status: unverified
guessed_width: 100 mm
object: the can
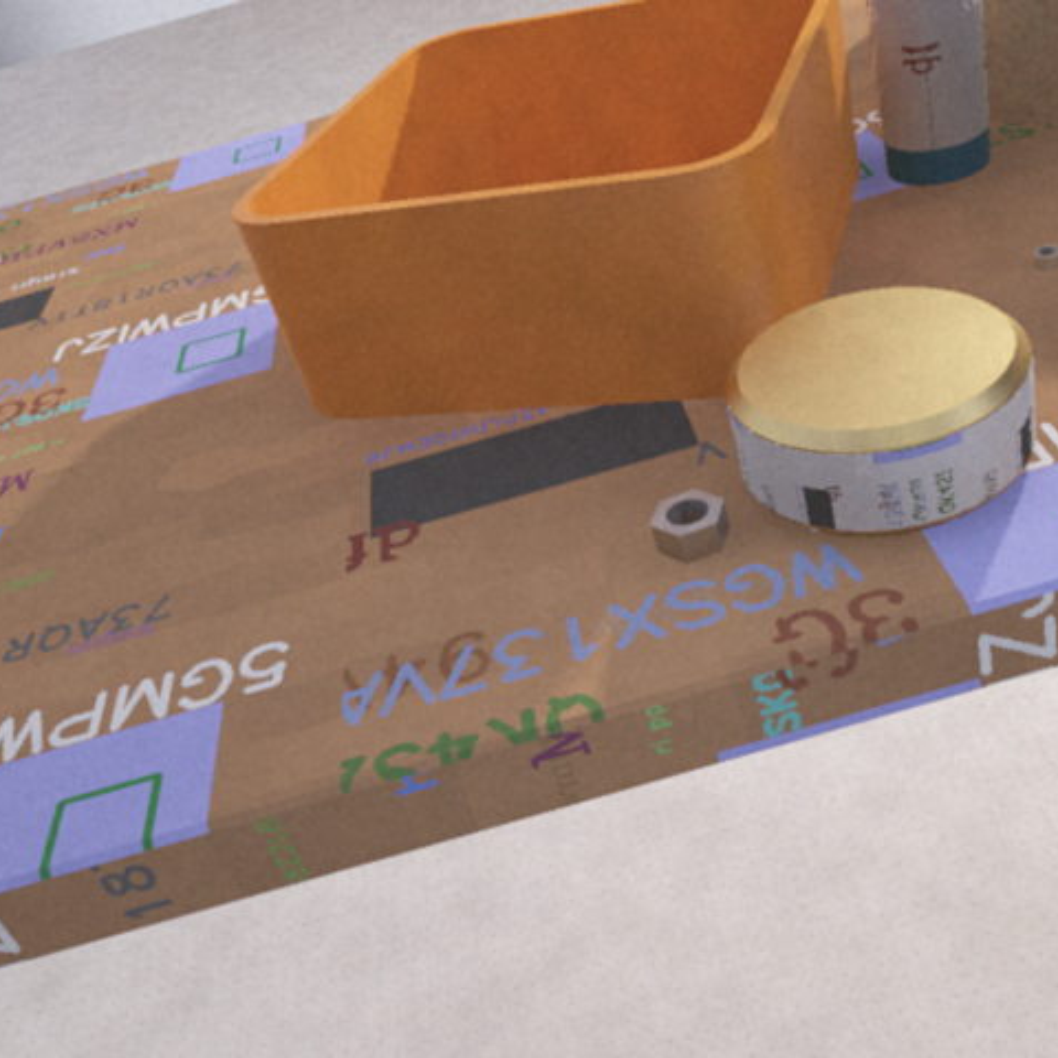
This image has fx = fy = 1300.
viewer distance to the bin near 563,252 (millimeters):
413
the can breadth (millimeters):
81
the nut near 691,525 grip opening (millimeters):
20
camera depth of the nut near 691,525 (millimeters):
361
